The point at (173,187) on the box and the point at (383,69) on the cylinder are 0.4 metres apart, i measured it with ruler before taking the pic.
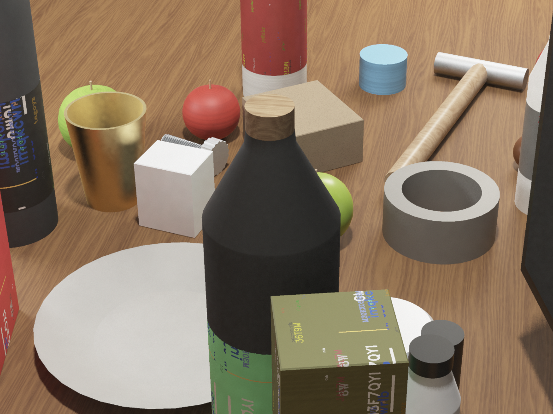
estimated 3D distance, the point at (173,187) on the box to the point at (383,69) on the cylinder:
0.4 metres
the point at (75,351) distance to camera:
1.064 metres
